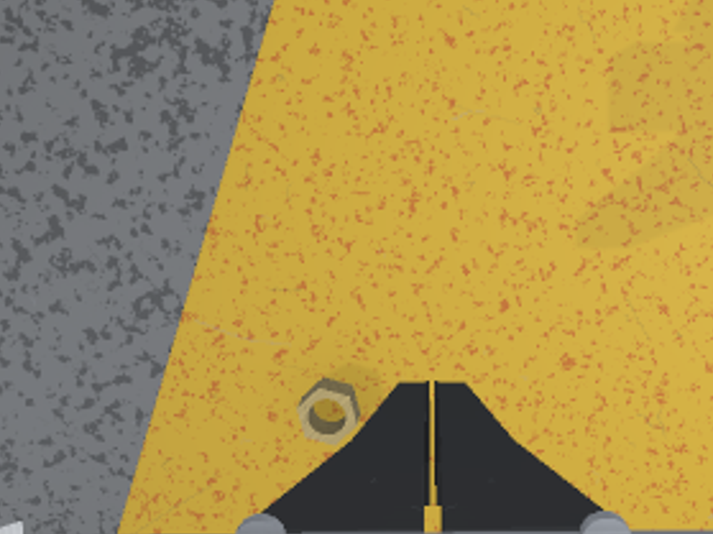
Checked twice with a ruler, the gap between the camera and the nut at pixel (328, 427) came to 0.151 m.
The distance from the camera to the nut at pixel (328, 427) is 0.151 m.
